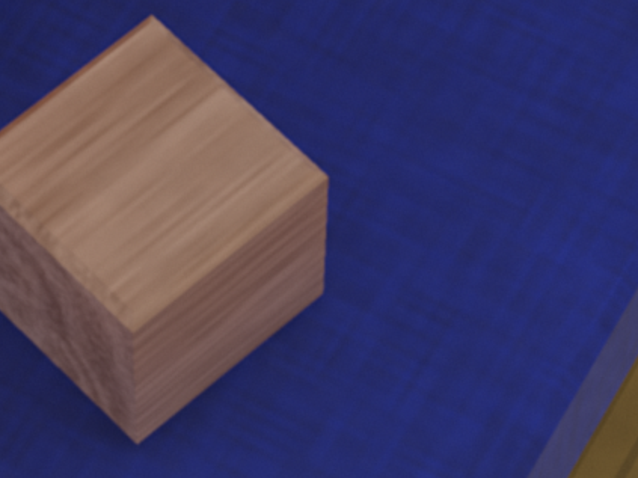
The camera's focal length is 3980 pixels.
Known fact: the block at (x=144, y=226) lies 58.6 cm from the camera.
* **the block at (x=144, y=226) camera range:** 58.6 cm.
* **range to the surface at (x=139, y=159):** 59.2 cm.
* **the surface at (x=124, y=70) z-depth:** 60 cm.
